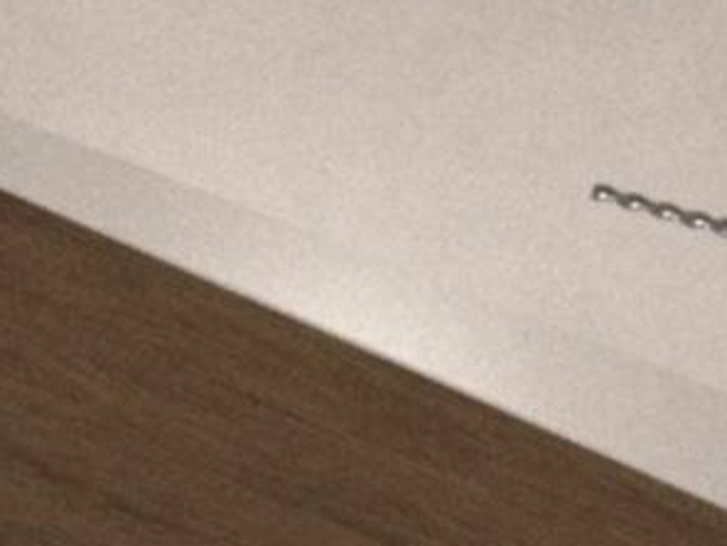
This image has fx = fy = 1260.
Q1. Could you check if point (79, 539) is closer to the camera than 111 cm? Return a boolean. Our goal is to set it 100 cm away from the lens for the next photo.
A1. false

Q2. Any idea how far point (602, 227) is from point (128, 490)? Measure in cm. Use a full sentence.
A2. Between point (602, 227) and point (128, 490), the distance is 113.2 cm.

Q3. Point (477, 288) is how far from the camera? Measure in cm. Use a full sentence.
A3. Measured from the camera, point (477, 288) is 30.1 cm away.

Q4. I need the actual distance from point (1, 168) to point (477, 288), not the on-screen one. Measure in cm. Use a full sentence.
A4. Measured point to point, point (1, 168) and point (477, 288) are 11.4 cm apart.

